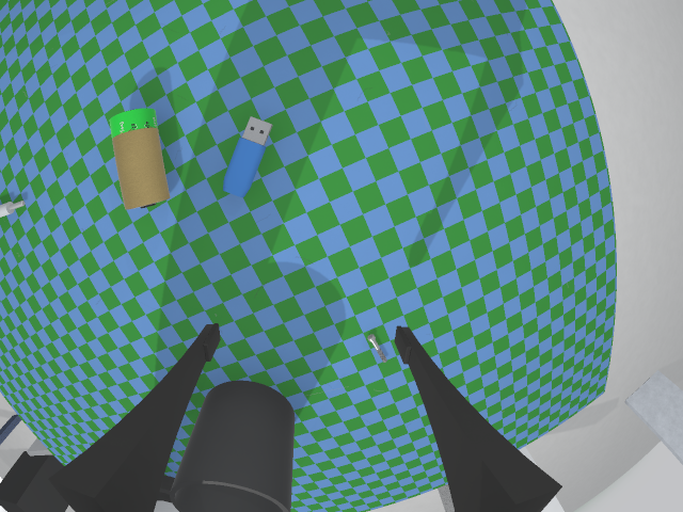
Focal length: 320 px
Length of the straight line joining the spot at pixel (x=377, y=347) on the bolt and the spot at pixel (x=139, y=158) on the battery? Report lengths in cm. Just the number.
17.4
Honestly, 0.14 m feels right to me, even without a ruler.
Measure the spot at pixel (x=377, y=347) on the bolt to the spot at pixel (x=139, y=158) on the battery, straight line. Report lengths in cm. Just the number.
17.4
